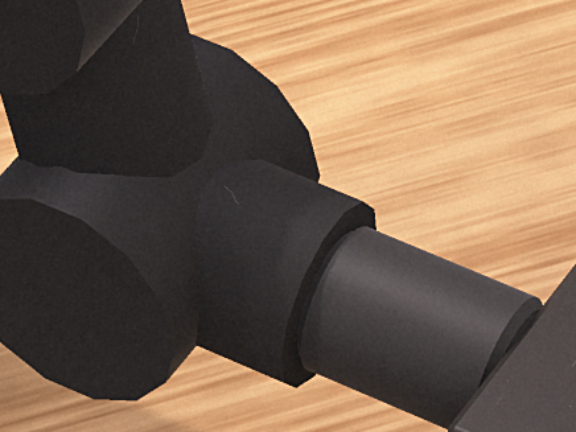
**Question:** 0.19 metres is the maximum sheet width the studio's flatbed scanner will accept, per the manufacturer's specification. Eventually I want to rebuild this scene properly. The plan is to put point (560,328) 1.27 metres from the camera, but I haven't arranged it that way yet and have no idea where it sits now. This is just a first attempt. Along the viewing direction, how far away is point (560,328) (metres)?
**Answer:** 1.52

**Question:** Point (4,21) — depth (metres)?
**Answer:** 1.49

